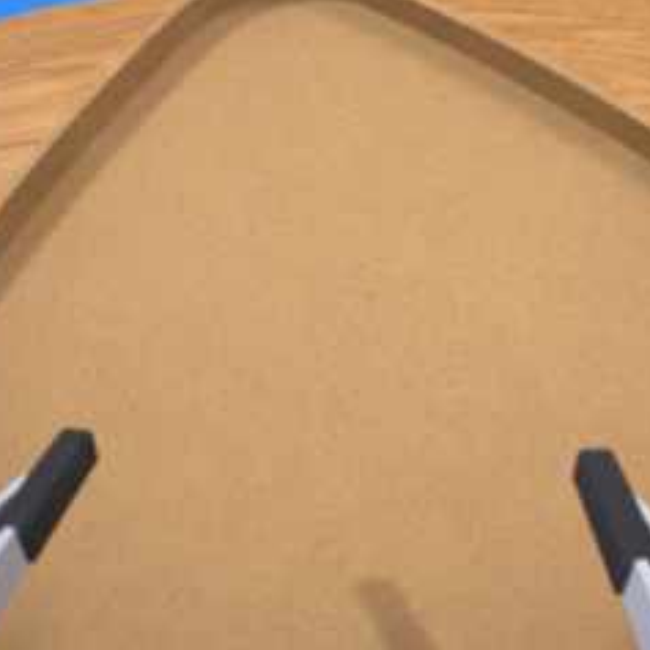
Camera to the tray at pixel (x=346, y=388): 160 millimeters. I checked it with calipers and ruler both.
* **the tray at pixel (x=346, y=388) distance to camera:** 160 millimeters
